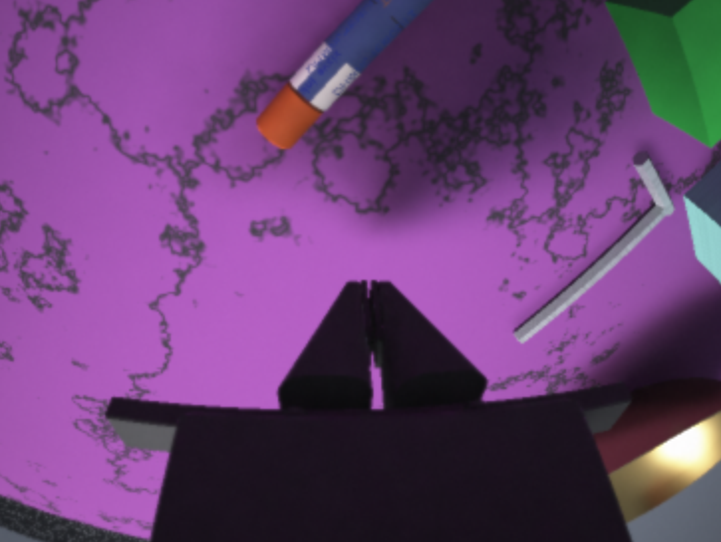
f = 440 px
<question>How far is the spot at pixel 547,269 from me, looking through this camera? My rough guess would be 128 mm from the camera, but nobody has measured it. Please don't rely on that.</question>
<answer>about 153 mm</answer>
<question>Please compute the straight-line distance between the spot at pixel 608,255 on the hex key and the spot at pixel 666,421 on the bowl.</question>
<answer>about 94 mm</answer>
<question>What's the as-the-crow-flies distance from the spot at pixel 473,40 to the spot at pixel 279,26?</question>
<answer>about 51 mm</answer>
